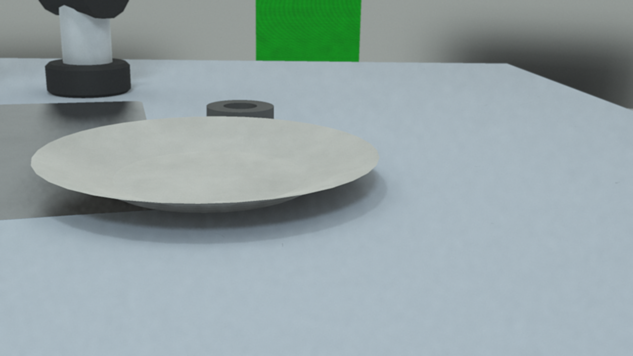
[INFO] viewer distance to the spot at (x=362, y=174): 44.1 cm
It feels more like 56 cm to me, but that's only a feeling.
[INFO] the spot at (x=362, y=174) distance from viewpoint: 44.1 cm
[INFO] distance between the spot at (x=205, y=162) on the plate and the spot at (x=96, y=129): 9.3 cm
